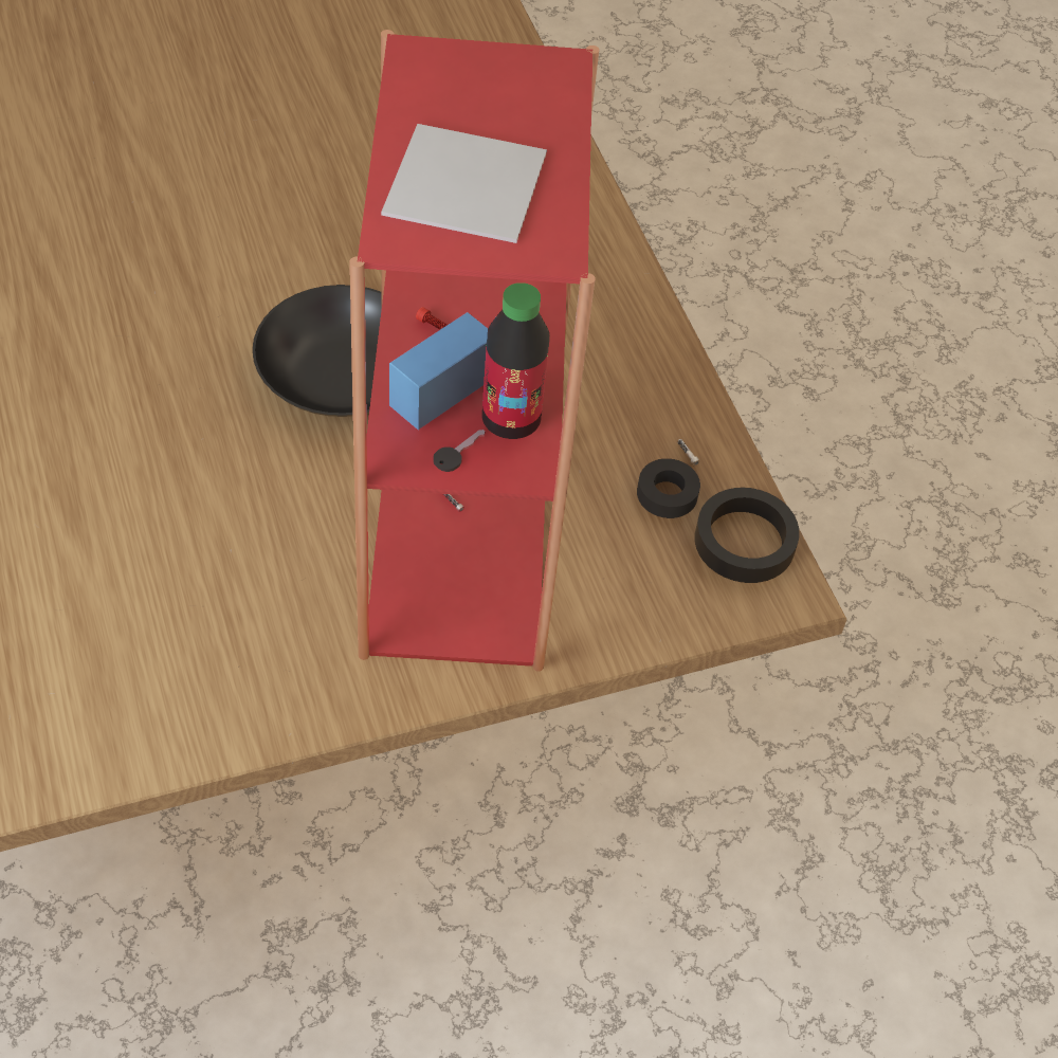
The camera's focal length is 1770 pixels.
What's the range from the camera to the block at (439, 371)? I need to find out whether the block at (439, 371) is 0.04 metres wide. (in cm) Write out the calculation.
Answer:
Real span ≈ 6.3 cm
Edge pixels: (421, 342), (461, 400)
Apparent span = √((461 - 421)² + (400 - 342)²) = 70 px
Distance = focal length · real span / apparent span = 1770 · 6.3 / 70 = 159.3 cm
